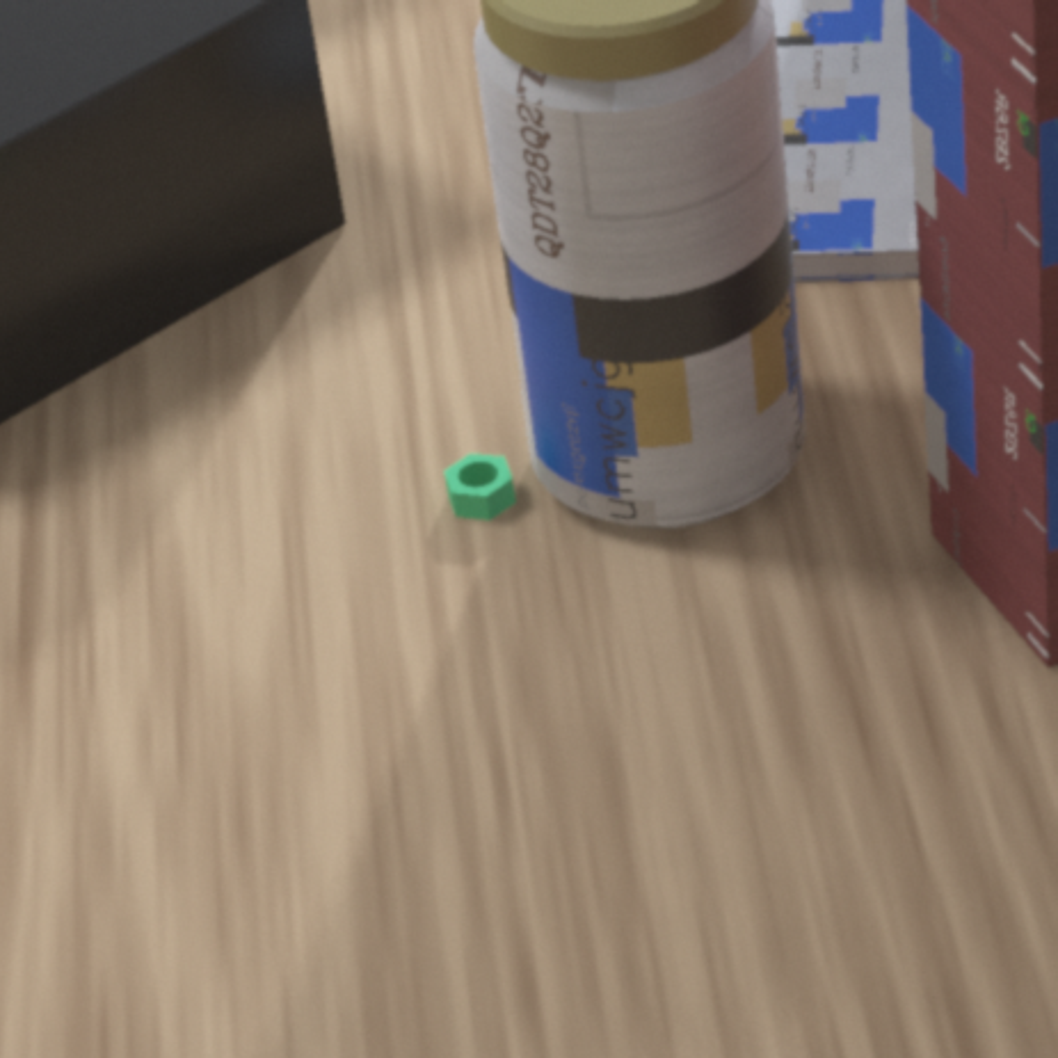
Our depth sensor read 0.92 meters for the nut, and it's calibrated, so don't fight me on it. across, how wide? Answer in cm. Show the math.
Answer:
Depth: about 92.0 cm, as given
Endpoints: (449, 491), (512, 481)
Size in pixels = sqrt((512 - 449)^2 + (491 - 481)^2) = 64 px
Focal length: about 3630 px
Physical size = depth * size in pixels / focal length = 92.0 * 64 / 3630 = 1.6 cm
